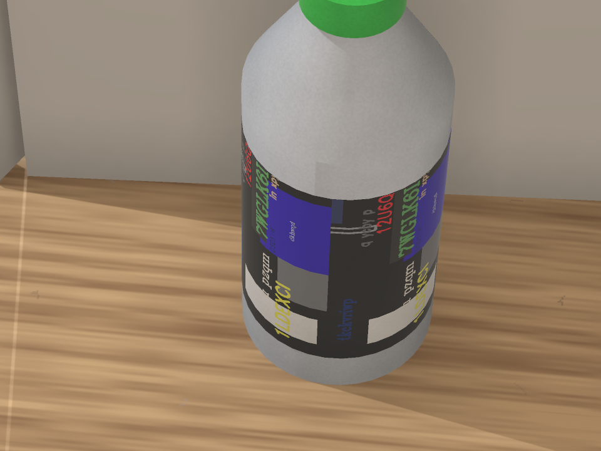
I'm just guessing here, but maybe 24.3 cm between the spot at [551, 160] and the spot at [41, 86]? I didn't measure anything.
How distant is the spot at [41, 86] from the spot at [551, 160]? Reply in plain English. A string stretched from the spot at [551, 160] to the spot at [41, 86] would measure 16.9 cm.
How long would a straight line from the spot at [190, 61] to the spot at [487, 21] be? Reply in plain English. In the real scene, the spot at [190, 61] and the spot at [487, 21] are separated by 9.5 cm, point to point.
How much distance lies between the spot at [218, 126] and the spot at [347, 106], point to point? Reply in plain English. Taking depth into account, the spot at [218, 126] and the spot at [347, 106] are 12.6 cm apart.
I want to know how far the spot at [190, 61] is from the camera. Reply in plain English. The camera sees the spot at [190, 61] at a depth of 75.6 cm.
